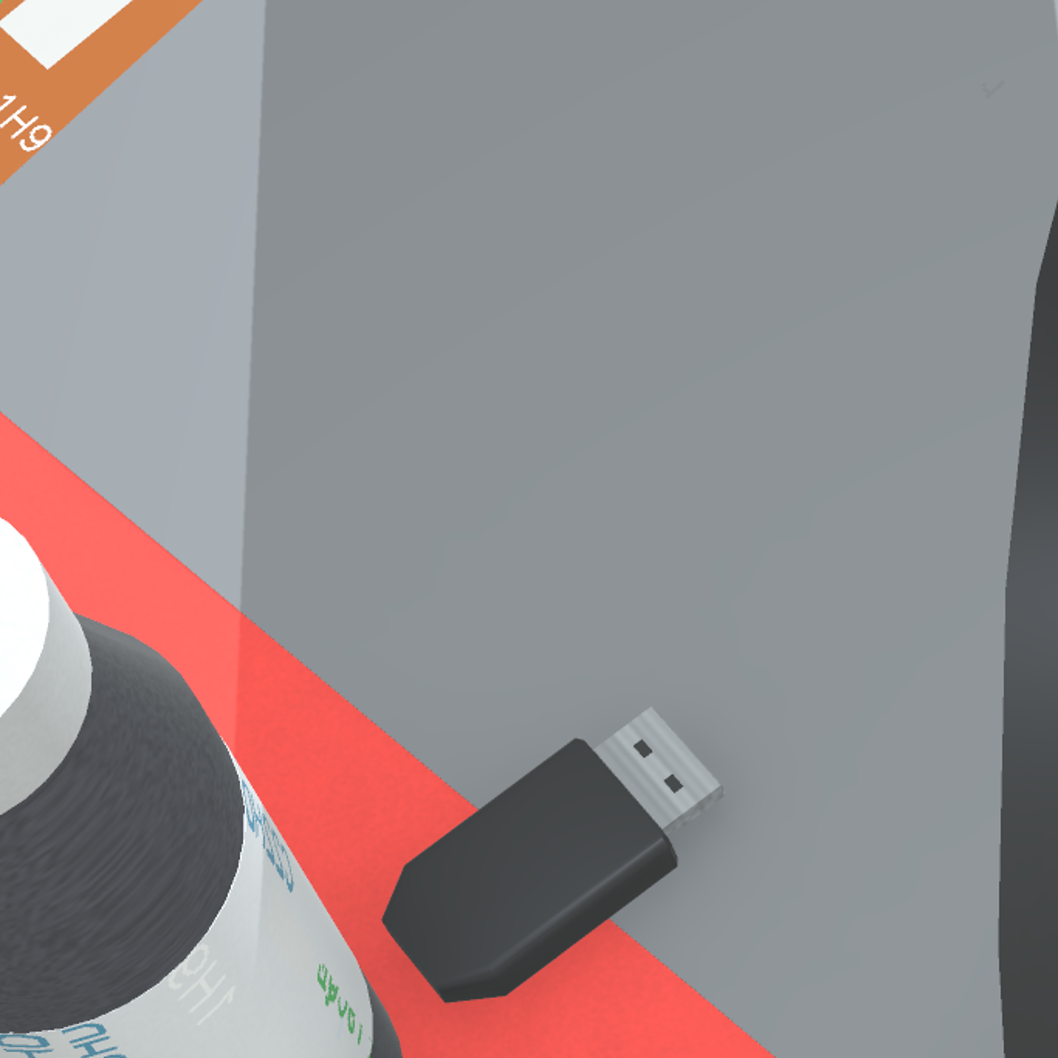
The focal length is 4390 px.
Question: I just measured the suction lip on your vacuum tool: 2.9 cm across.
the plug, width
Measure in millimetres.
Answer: 20

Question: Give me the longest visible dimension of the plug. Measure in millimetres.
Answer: 41

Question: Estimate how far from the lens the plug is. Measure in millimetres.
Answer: 506

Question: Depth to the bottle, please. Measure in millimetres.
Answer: 428

